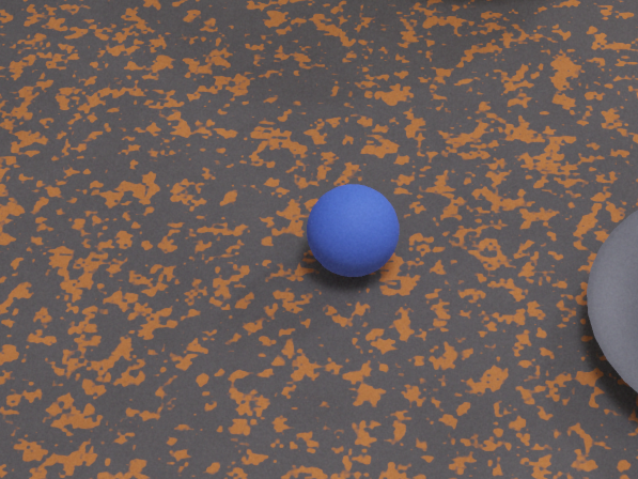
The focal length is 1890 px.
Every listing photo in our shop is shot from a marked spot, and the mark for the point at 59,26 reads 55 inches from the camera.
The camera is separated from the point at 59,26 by 55 inches.
